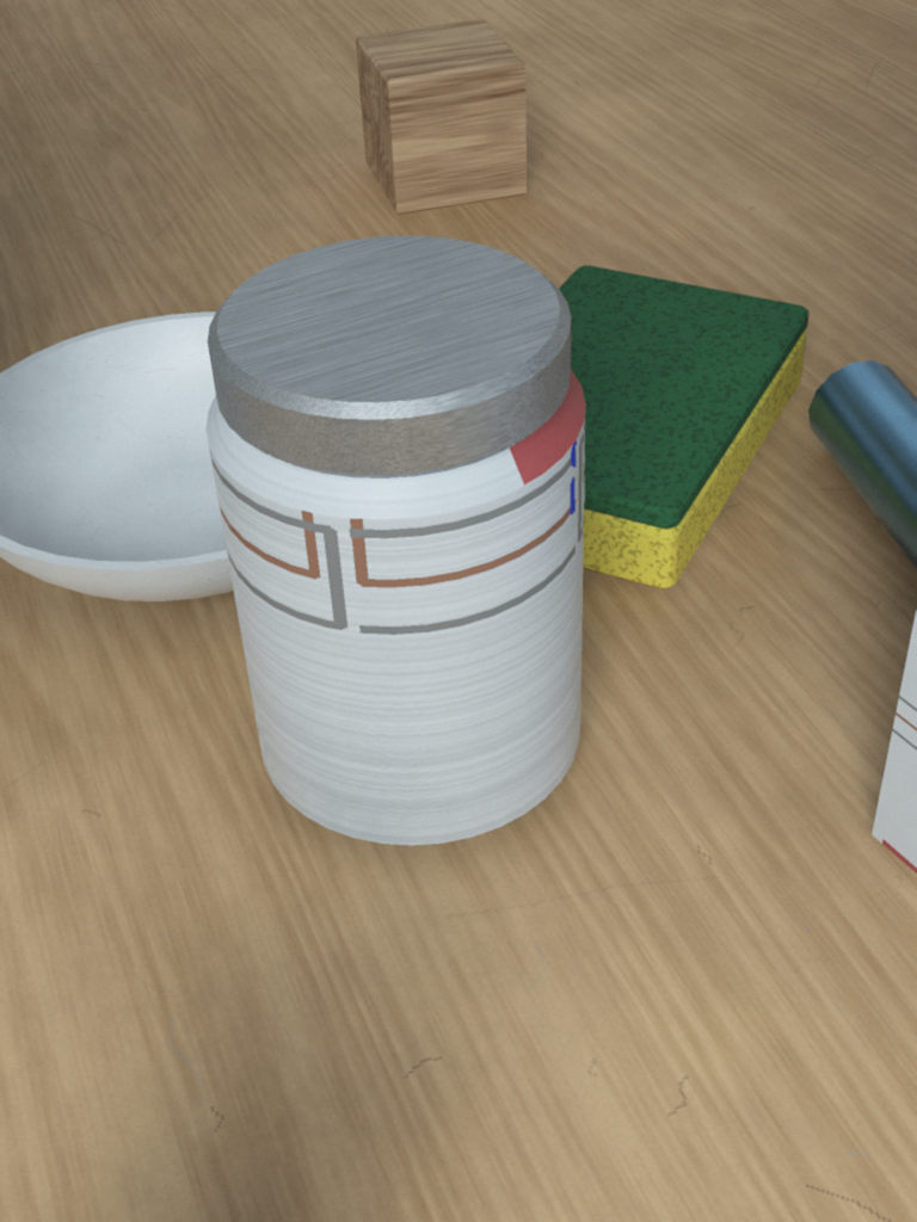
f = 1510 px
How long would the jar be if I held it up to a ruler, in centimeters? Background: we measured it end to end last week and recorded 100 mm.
10
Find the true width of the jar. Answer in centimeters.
5.6
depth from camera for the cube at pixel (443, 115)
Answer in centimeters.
44.1
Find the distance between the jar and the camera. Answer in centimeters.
21.4
